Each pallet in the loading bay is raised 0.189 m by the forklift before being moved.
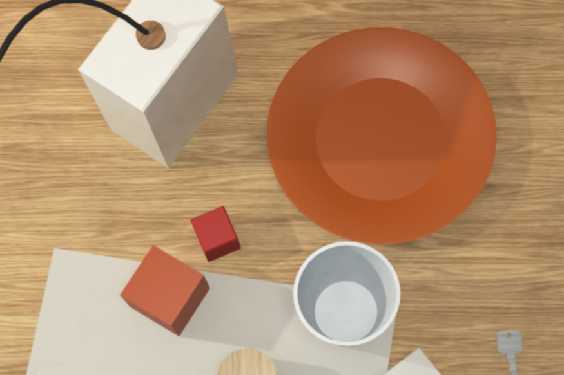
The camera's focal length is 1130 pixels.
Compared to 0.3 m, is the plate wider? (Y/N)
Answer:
N
